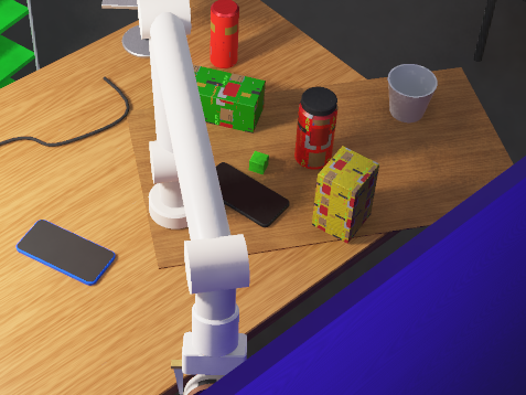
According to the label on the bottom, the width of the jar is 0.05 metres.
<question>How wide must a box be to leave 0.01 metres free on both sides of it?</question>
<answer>That would be 0.07 metres.</answer>
